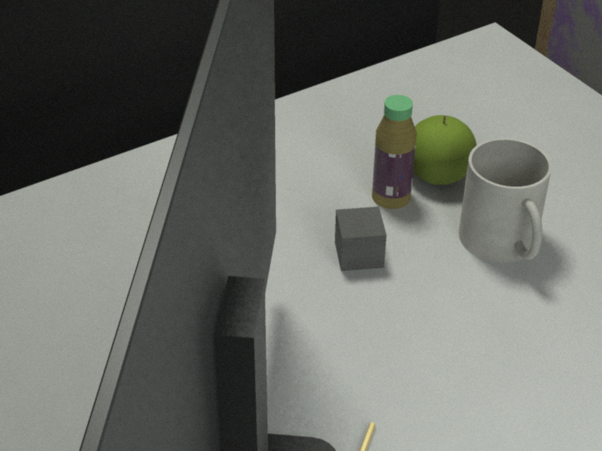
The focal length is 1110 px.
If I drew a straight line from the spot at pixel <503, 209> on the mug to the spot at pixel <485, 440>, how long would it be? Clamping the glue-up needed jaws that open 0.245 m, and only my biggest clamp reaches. They're about 0.249 m apart.
